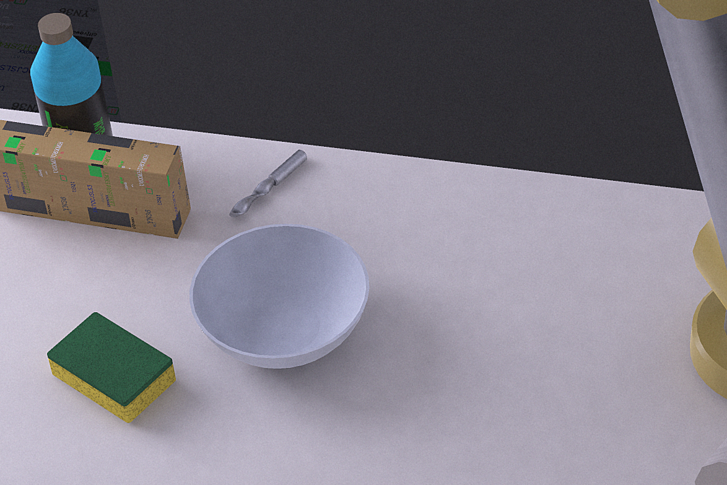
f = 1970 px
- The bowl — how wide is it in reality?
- Approx. 0.16 m.
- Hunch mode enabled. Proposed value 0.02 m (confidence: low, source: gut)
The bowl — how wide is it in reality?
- Approx. 0.16 m.
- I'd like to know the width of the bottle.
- Approx. 0.06 m.
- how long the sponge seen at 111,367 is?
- Approx. 0.1 m.
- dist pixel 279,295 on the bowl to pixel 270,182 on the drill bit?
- Approx. 0.14 m.
